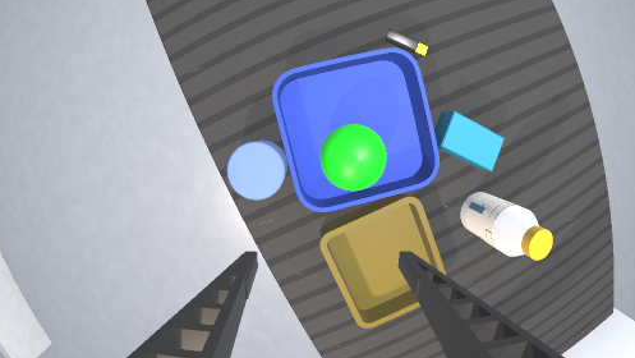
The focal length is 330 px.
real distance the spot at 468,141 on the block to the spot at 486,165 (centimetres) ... 3.5
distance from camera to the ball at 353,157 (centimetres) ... 29.7
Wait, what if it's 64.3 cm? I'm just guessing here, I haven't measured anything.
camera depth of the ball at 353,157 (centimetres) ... 29.7
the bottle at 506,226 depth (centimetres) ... 28.5
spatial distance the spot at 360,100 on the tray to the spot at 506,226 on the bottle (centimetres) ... 20.2
